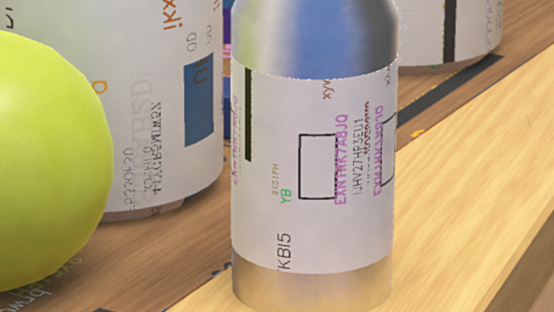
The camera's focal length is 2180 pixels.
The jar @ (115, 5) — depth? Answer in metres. roughly 0.667 m
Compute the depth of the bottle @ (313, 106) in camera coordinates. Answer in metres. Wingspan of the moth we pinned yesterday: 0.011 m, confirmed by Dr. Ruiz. roughly 0.609 m
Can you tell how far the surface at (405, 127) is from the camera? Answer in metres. roughly 0.78 m
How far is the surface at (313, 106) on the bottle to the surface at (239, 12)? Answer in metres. roughly 0.034 m
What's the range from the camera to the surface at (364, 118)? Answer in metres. roughly 0.615 m
